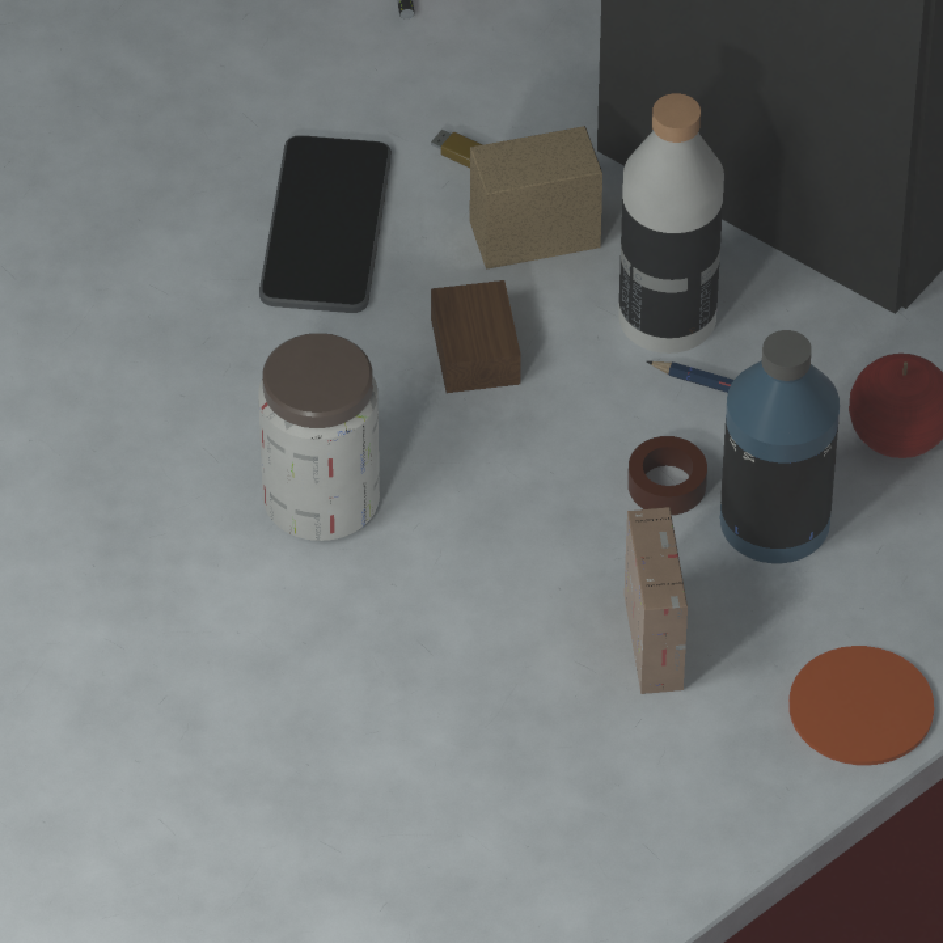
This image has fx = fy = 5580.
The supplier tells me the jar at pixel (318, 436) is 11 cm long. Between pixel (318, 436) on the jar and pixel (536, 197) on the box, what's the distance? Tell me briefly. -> I get 22 cm.
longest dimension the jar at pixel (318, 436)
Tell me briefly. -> From what you told me, 11 cm.
